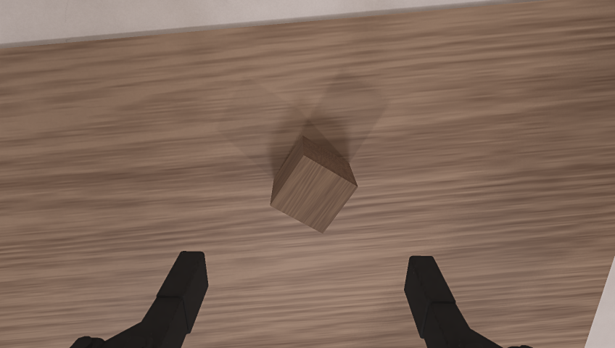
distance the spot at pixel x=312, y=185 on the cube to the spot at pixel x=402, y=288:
14 cm
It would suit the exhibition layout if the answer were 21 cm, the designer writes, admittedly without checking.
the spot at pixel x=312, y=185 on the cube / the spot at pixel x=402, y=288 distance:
14 cm
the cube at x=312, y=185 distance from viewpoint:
20 cm
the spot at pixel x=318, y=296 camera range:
29 cm
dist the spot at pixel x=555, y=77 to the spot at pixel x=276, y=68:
18 cm
